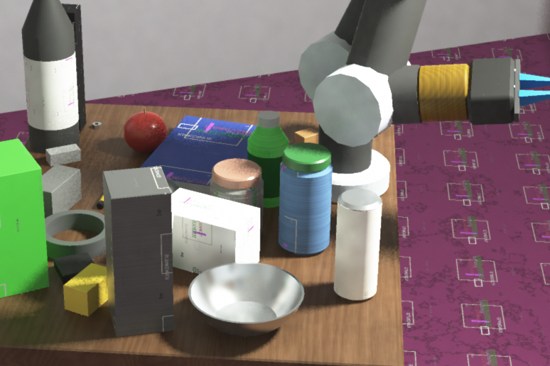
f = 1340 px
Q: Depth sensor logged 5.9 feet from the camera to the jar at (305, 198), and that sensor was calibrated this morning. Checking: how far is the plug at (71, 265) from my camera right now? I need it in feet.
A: 5.8 feet
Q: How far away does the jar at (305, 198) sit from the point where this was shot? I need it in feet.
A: 5.9 feet
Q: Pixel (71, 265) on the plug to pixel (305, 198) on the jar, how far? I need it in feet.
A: 1.1 feet
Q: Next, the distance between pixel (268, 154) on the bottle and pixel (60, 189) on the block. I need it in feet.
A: 1 foot
